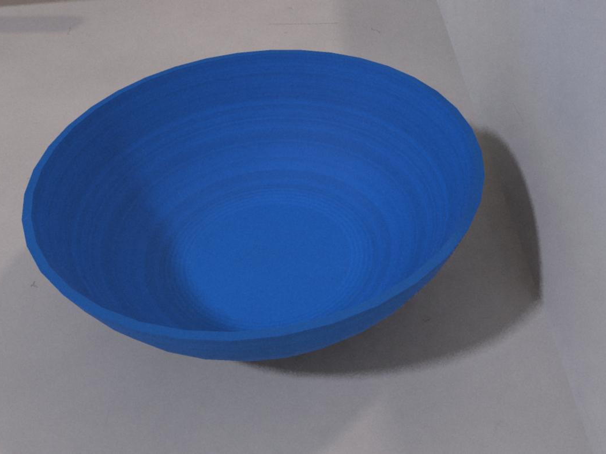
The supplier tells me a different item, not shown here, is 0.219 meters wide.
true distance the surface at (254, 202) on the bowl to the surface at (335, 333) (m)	0.116
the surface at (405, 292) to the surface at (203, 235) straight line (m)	0.115
